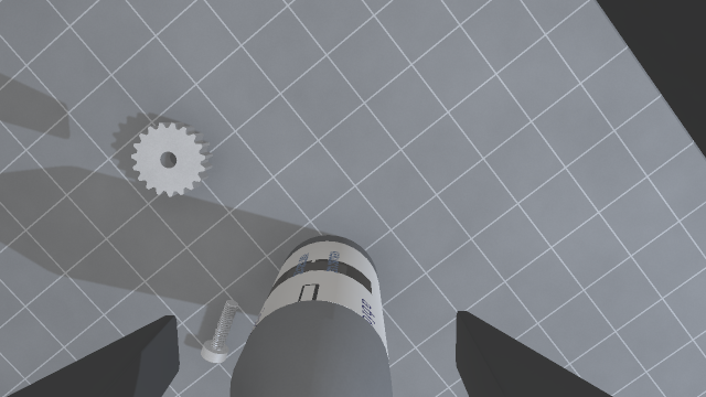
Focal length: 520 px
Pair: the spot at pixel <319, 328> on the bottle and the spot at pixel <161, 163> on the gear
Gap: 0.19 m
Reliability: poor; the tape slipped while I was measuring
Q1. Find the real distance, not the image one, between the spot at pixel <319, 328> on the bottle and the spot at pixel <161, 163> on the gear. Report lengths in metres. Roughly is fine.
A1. 0.15 m

